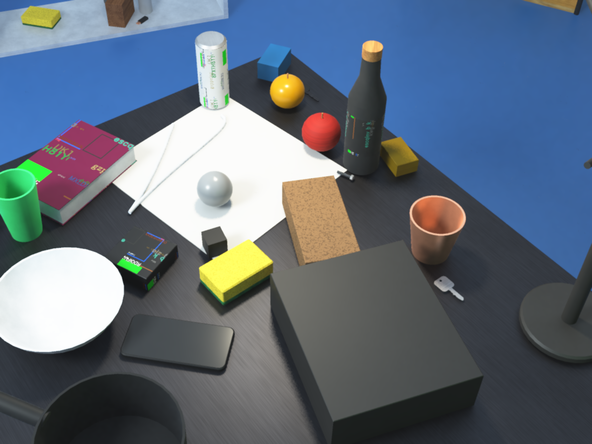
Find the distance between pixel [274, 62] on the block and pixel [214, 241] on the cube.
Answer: I'd say 45.3 cm.
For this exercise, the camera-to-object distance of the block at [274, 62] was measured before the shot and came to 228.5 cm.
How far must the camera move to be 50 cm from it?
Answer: Going by the figure you gave, it's 178.5 cm.
